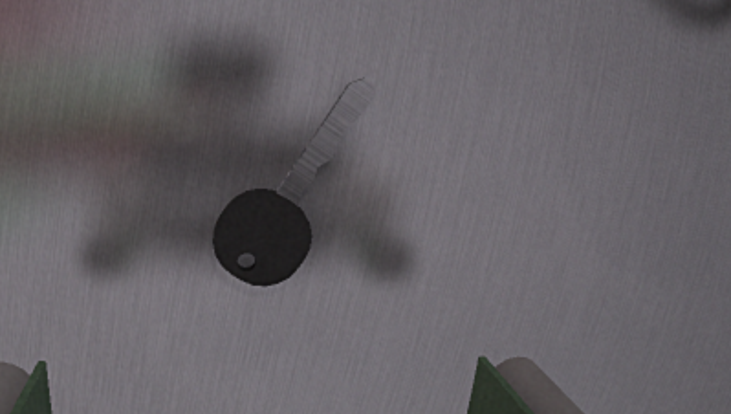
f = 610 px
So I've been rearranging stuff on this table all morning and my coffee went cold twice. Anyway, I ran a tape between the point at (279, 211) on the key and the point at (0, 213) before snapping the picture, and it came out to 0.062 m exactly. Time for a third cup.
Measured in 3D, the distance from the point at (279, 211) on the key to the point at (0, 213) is 0.062 m.
